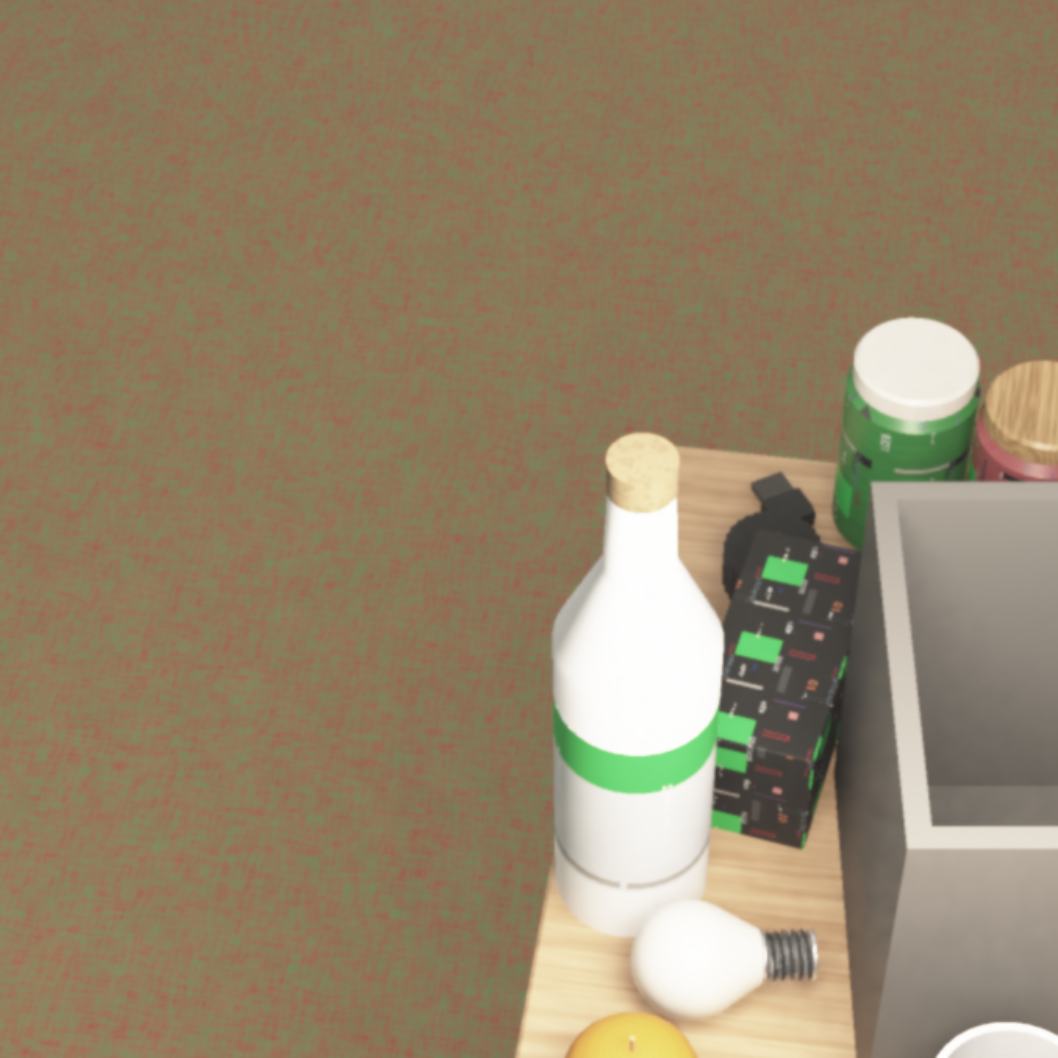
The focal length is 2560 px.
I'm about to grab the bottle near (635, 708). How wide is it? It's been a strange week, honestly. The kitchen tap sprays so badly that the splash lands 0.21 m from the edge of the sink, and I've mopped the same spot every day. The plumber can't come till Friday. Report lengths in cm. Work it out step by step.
Distance from the camera ≈ 113.5 cm
Opposite edges: (554, 685), (719, 685)
Size in pixels = 719 − 554 = 165 px
Real size = distance from the camera × size in pixels / focal length = 113.5 × 165 / 2560 = 7.3 cm
